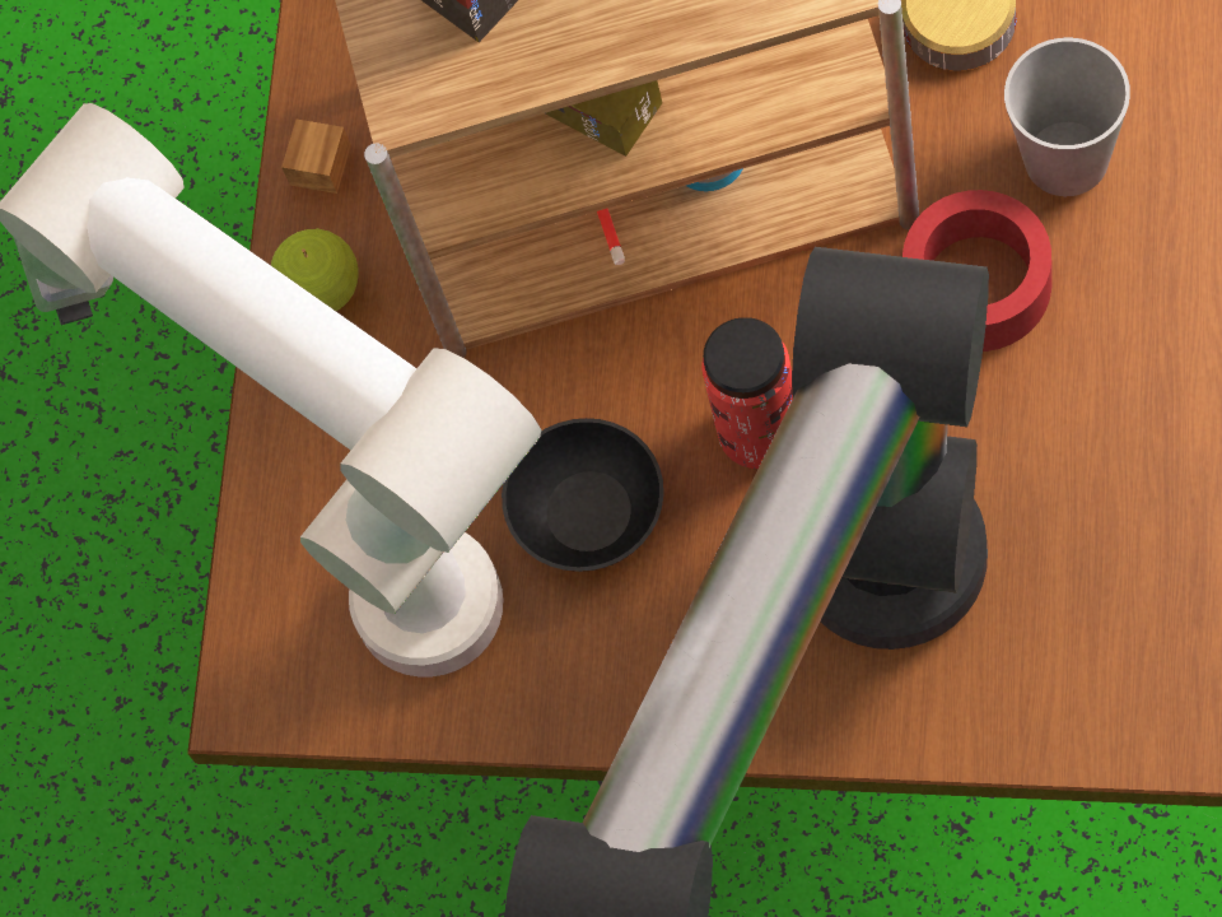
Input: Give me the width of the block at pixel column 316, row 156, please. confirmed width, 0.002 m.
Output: I think there's been a mix-up: it looks like 0.04 m, not 0.002 m.
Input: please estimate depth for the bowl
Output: ~2.55 m
